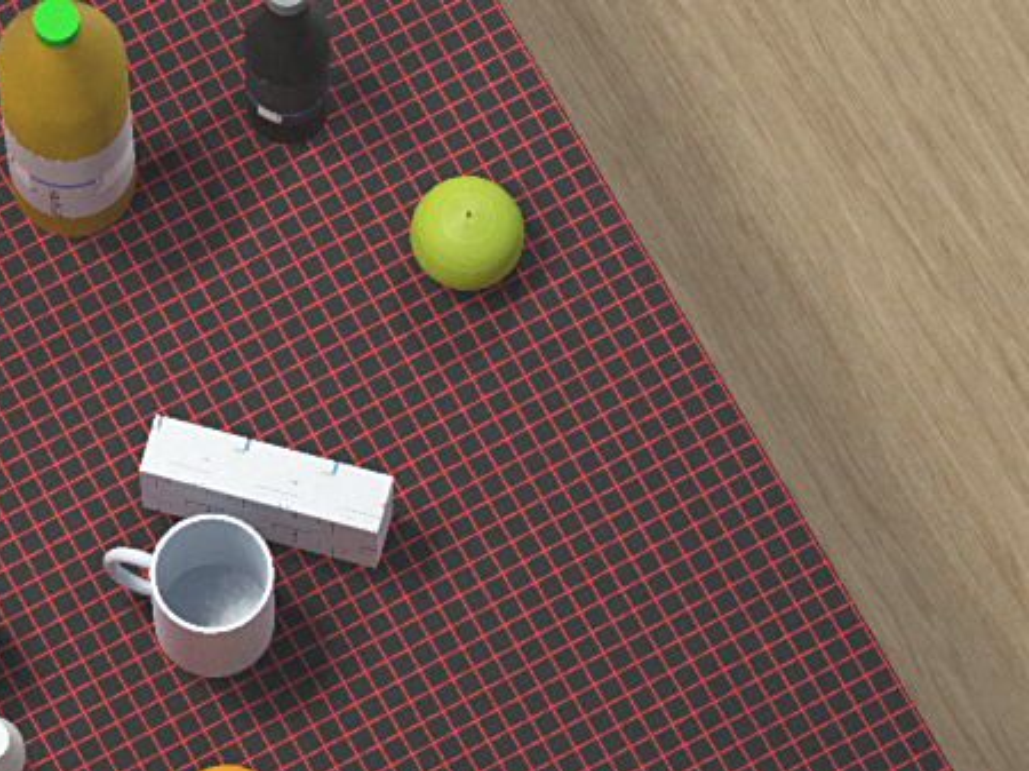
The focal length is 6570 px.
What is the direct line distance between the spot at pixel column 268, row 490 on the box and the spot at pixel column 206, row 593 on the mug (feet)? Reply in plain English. The segment joining the spot at pixel column 268, row 490 on the box and the spot at pixel column 206, row 593 on the mug has a length of 0.3 ft.
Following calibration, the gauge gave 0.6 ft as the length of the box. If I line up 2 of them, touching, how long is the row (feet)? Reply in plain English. Going by the figure you gave, it's 1.2 ft.
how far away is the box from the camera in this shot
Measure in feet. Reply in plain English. The distance from the camera to the box is 15.6 ft.
